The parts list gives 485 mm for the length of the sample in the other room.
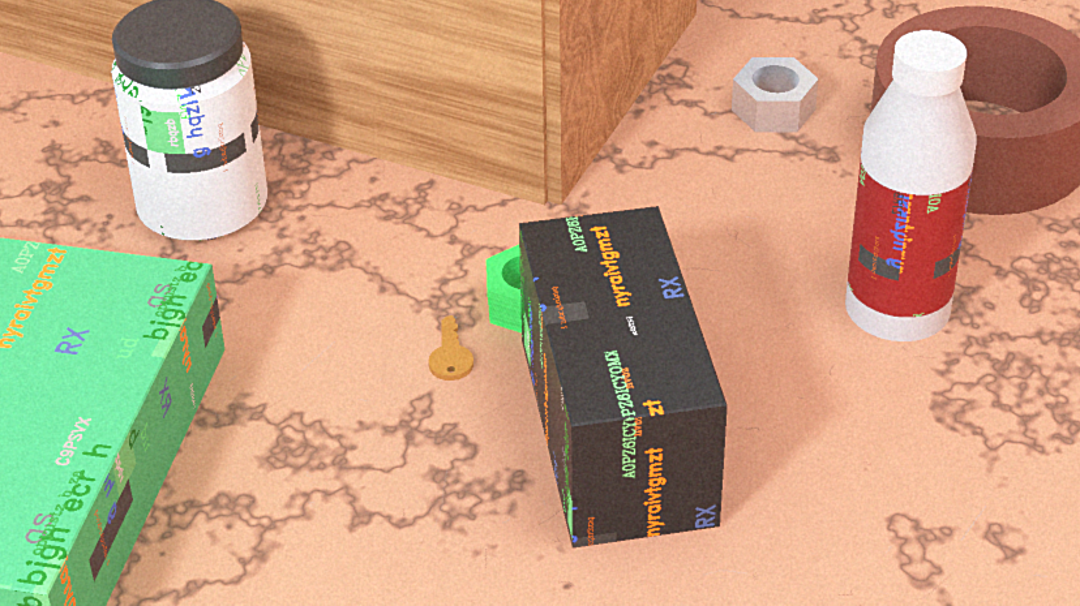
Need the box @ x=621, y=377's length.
I'd say 143 mm.
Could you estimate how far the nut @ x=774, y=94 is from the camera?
Close to 1057 mm.
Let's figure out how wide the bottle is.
Something like 47 mm.
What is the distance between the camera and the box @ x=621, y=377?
I'd say 821 mm.
